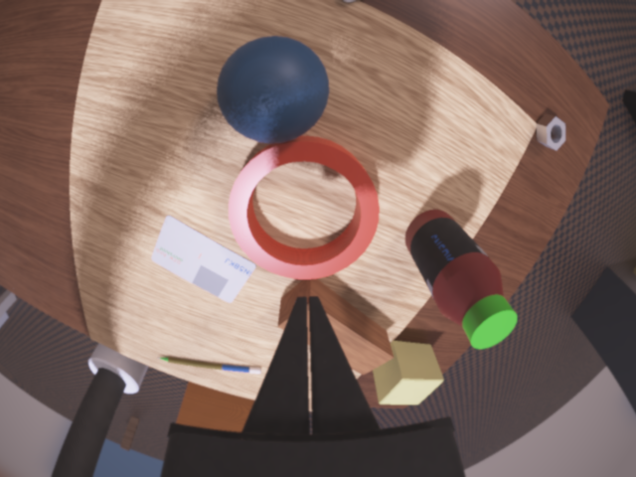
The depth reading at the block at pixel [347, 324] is 22.2 centimeters.
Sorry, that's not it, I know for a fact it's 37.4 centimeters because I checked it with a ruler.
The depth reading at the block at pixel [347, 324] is 37.4 centimeters.
